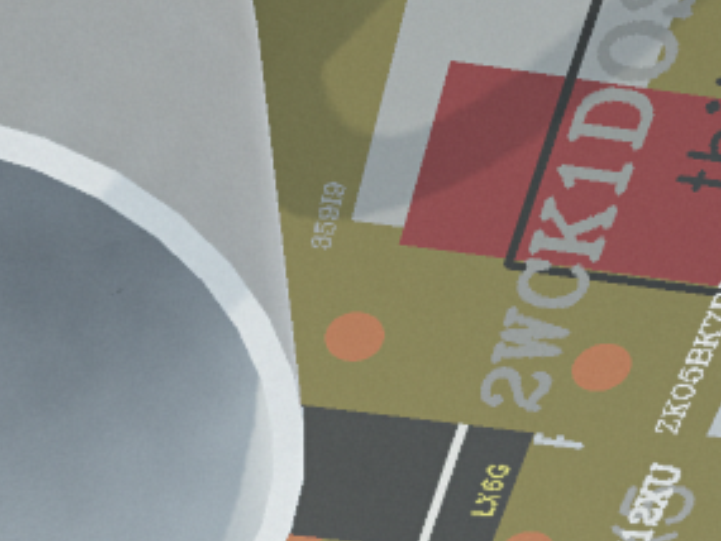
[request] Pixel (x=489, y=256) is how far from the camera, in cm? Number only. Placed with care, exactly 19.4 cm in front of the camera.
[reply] 19.4
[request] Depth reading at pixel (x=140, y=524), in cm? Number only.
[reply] 13.1
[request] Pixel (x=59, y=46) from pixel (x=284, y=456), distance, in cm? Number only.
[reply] 3.5
